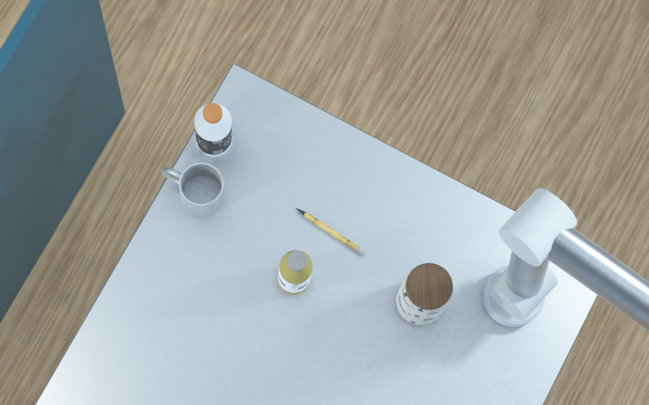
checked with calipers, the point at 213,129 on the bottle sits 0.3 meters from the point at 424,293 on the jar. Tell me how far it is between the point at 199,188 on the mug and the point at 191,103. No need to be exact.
0.6 meters
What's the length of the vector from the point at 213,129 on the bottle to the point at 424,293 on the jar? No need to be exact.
0.3 meters
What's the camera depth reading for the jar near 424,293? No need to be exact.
1.8 meters
